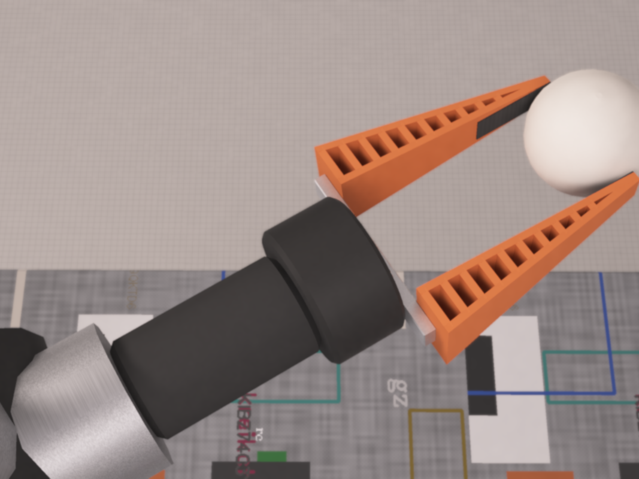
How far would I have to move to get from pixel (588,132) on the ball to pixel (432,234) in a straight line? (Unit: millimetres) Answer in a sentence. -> Going straight from pixel (588,132) on the ball to pixel (432,234) covers 972 mm.
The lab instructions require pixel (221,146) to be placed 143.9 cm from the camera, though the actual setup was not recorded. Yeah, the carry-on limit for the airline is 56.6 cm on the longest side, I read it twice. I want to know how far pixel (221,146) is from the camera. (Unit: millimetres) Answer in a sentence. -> In camera coordinates, pixel (221,146) has a depth of 1430 mm.
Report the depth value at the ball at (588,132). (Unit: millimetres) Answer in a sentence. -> The ball at (588,132) sits 410 mm from the camera.
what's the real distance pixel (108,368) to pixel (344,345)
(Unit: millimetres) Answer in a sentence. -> A straight line from pixel (108,368) to pixel (344,345) would be 93 mm long.
